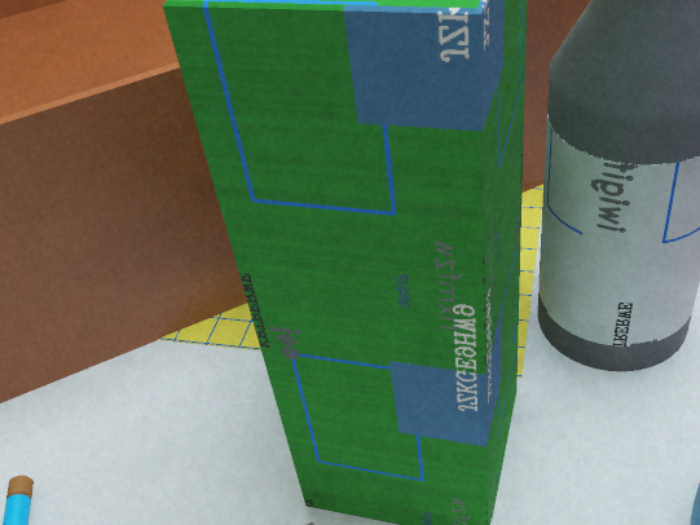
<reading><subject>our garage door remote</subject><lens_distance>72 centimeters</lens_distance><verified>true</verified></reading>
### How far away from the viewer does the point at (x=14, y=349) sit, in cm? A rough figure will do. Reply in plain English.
Approximately 34 centimeters.

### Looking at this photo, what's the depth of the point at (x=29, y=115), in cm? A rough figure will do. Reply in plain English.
Around 29 centimeters.

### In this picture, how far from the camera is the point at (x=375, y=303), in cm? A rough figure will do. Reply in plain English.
I'd estimate 21 centimeters.

